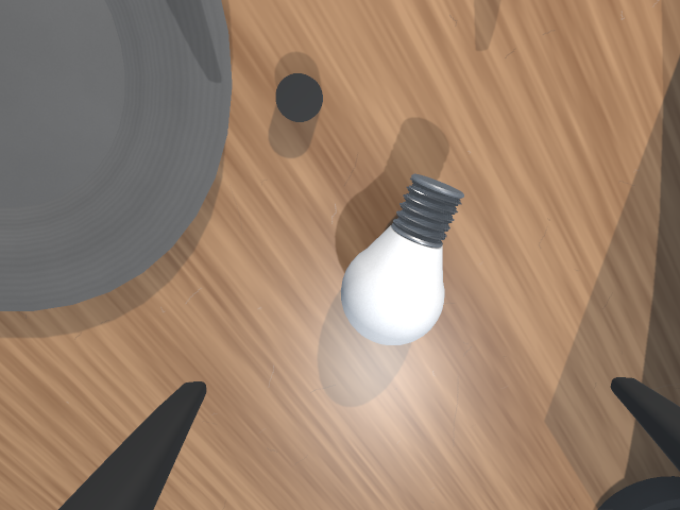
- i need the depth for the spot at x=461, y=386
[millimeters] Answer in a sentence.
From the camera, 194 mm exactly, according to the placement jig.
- The stated value is 194 mm.
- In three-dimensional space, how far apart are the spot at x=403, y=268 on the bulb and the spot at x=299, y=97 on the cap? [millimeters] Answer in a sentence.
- I get 64 mm.
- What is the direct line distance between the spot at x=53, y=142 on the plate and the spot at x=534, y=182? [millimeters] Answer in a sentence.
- I get 170 mm.
